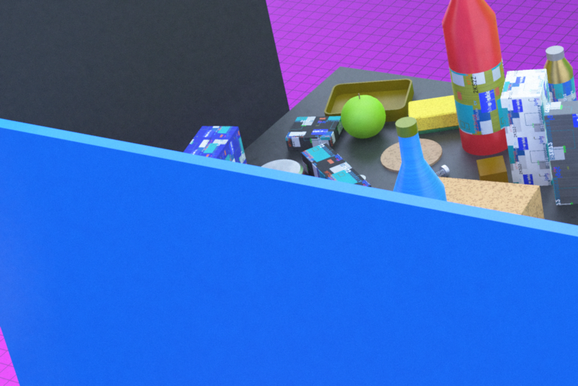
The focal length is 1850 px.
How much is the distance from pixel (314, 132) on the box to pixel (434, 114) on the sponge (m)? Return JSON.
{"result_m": 0.21}
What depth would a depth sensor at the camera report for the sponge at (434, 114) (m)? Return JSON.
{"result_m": 3.17}
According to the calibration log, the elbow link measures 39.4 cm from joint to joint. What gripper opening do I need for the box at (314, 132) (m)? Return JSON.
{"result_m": 0.09}
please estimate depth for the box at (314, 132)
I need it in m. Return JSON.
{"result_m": 3.21}
